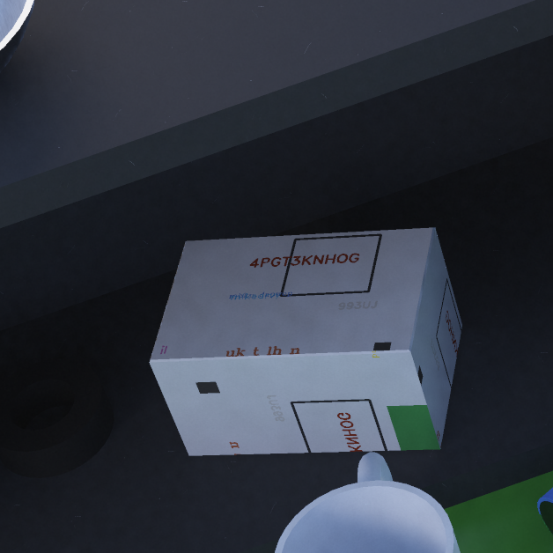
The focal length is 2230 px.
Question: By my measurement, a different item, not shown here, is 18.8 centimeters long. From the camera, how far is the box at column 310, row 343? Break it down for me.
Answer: Real size ≈ 14.2 cm
Endpoints: (154, 345), (460, 337)
Size in the image = sqrt((460 - 154)^2 + (345 - 337)^2) = 306 px
Depth = focal length * real size / size in the image = 2230 * 14.2 / 306 = 103.5 cm
